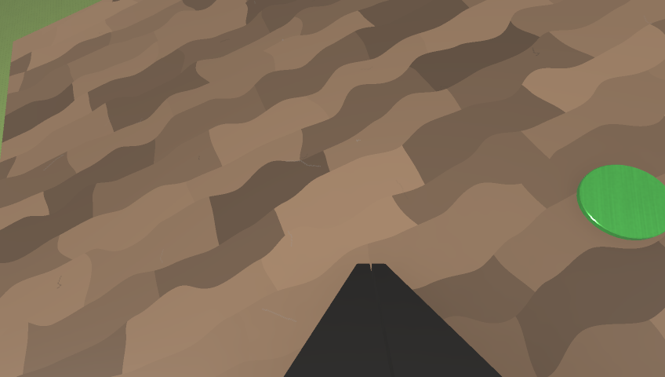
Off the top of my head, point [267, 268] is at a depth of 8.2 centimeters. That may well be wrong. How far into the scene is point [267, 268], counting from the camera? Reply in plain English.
The camera is 9.9 centimeters from point [267, 268].
